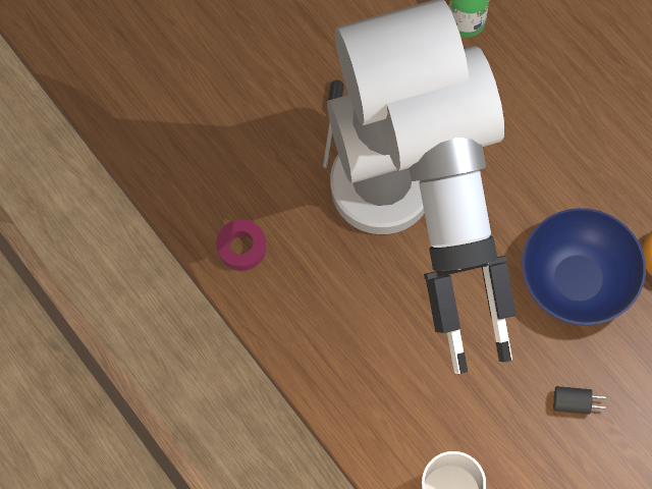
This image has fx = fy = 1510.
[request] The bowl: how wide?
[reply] around 0.15 metres
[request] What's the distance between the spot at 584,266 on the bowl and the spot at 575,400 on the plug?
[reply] around 0.19 metres
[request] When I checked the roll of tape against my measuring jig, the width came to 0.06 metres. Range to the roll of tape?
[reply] around 1.87 metres
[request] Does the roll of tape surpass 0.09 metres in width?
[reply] no
